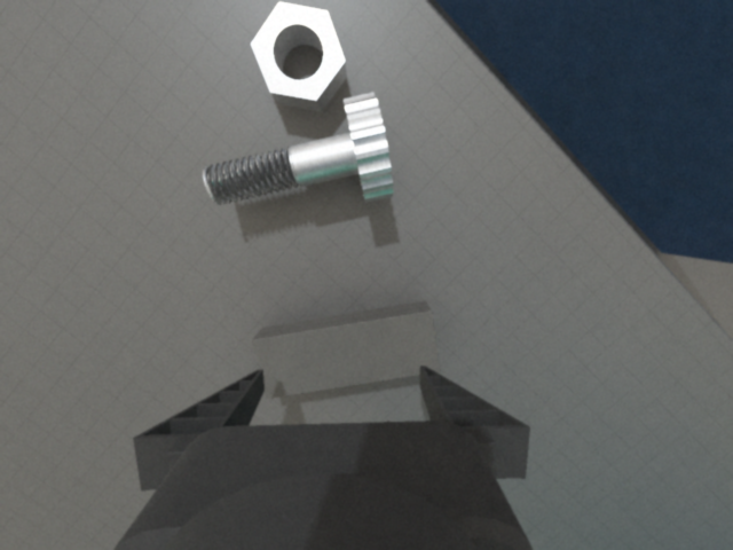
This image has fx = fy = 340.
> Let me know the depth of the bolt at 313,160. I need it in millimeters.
around 155 millimeters
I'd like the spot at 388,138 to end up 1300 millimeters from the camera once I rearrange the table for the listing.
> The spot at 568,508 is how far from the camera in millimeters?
around 232 millimeters
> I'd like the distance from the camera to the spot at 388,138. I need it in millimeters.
around 185 millimeters
